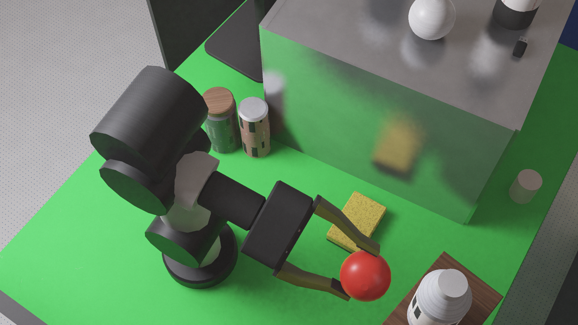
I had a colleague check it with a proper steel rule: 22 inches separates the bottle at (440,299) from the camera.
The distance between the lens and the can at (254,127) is 37 inches.
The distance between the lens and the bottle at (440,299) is 22 inches.
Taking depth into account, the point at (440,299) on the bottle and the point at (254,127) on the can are 18 inches apart.
